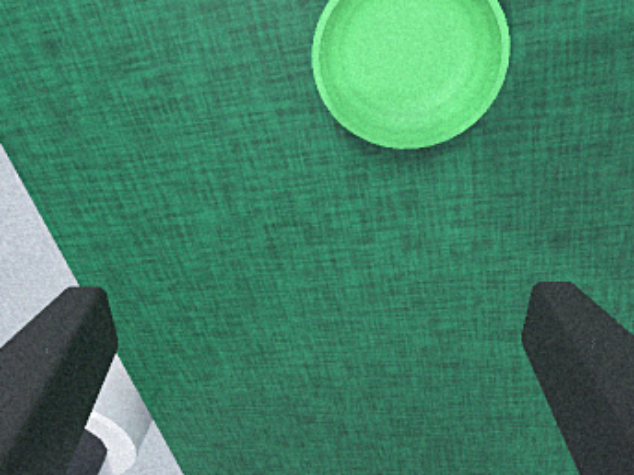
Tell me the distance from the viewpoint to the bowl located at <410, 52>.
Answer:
24.5cm
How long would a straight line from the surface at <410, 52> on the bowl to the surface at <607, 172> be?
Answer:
11.2cm
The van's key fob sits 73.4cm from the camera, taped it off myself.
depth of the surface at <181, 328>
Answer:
36.9cm
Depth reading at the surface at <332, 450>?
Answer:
42.4cm
